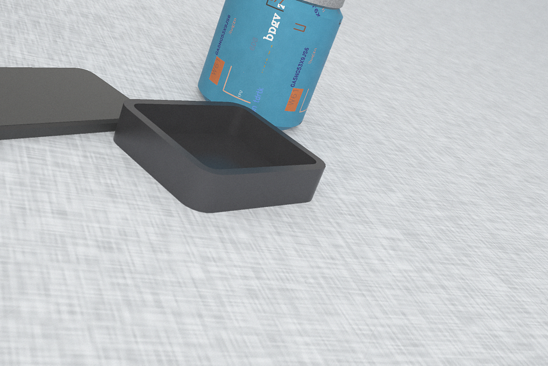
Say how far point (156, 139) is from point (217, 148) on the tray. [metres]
~0.07 m

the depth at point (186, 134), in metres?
~0.477 m

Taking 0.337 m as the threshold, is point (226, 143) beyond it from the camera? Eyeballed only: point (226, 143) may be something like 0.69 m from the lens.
Yes

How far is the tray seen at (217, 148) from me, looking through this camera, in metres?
~0.474 m

